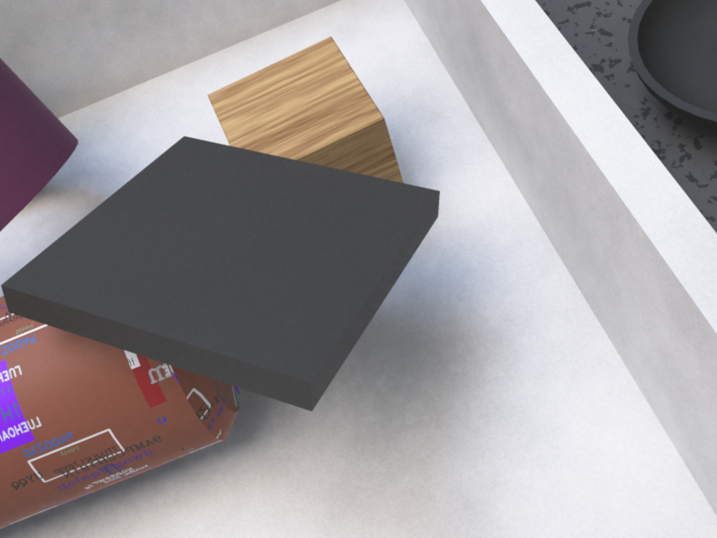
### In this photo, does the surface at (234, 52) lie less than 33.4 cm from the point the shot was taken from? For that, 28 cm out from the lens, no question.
Yes.

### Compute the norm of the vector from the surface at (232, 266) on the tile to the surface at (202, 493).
6.1 cm.

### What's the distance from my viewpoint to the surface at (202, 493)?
19.4 cm.

